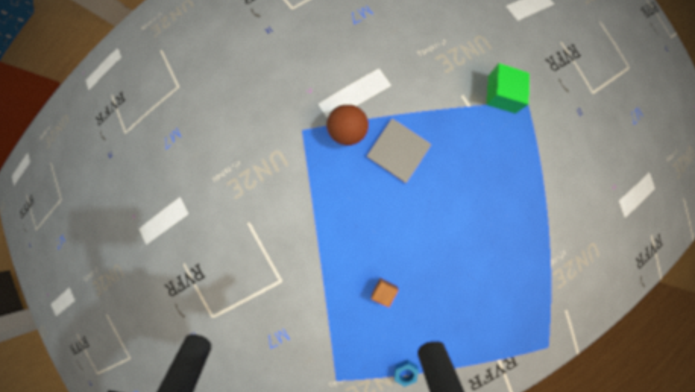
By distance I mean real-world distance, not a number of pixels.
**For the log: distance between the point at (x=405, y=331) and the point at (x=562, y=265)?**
8 inches

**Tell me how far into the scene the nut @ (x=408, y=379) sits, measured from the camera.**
12.7 inches

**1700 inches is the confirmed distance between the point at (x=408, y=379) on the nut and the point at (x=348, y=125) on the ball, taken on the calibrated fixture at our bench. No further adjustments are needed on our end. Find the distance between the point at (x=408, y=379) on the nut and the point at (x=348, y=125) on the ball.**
I think there's been a mix-up: it looks like 11 inches, not 1700 inches.

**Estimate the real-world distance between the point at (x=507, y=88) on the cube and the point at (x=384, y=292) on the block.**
9.6 inches

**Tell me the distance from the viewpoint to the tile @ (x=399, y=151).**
13.3 inches

